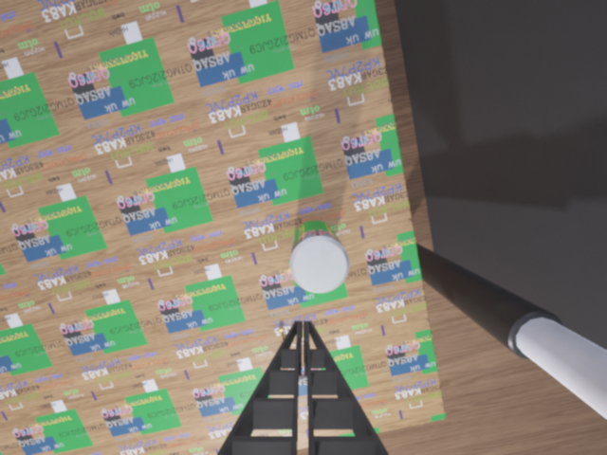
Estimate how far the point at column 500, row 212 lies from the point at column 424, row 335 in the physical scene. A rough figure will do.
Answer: About 47 cm.
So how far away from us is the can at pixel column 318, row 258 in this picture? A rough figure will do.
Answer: About 25 cm.
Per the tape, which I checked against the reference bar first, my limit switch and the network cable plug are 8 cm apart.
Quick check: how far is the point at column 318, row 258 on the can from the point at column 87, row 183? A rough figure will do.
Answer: About 37 cm.
